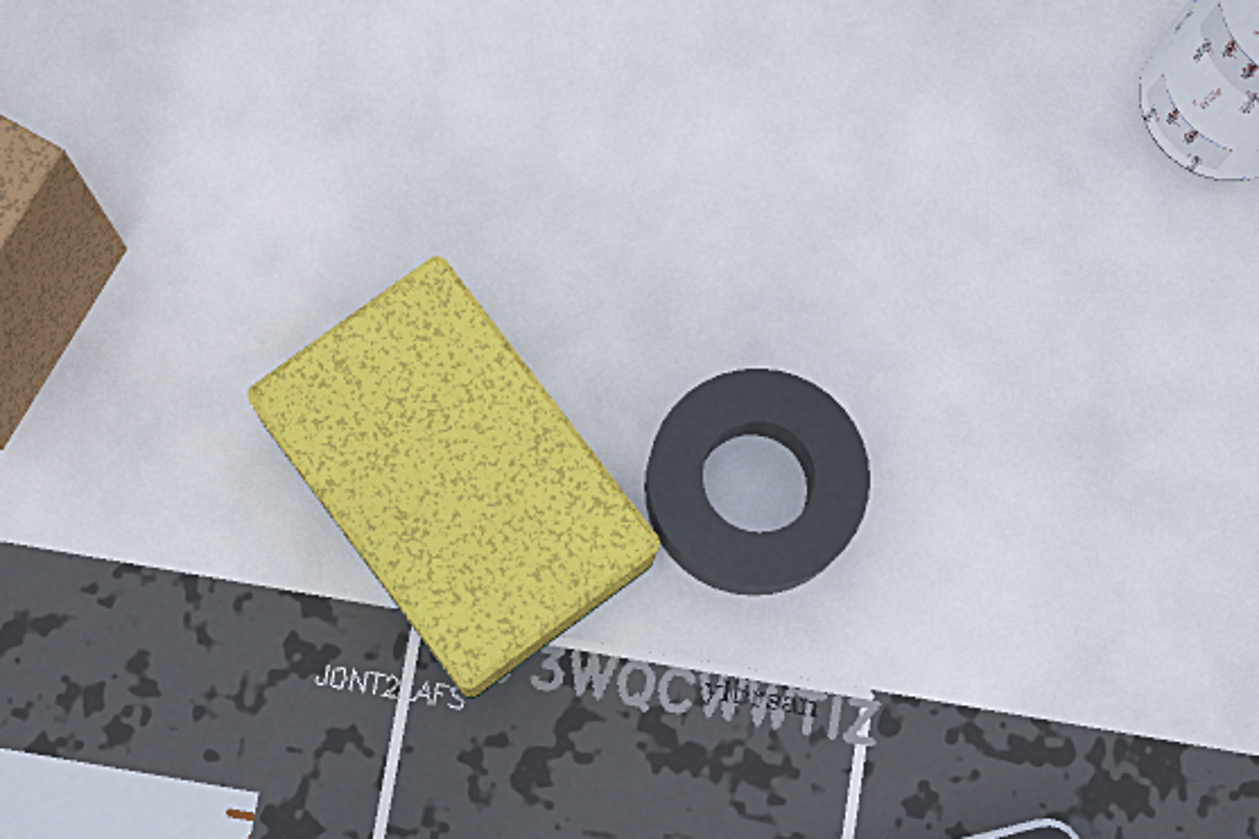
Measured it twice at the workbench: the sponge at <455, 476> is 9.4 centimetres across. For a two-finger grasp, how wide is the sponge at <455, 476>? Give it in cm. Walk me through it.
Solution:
Real size = 9.4 cm (from the question)
No estimate is needed, so the answer is 9.4 cm.
